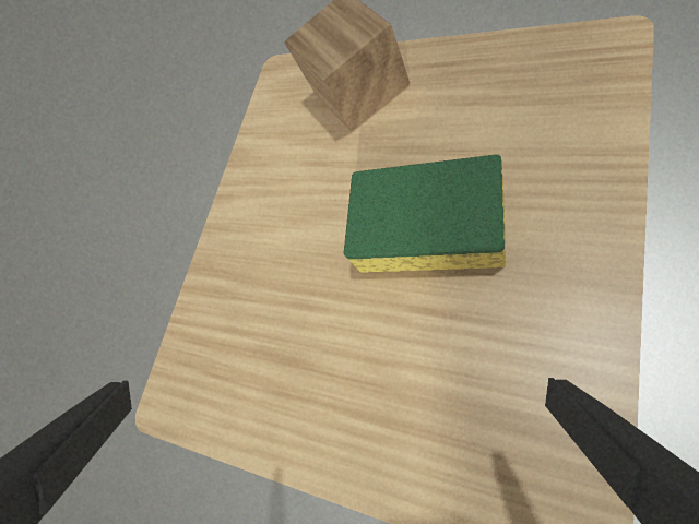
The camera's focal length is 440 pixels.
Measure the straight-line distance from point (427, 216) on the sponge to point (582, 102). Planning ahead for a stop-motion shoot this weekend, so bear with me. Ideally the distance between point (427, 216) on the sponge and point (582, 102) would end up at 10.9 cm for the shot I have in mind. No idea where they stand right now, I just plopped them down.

Roughly 12.3 cm.

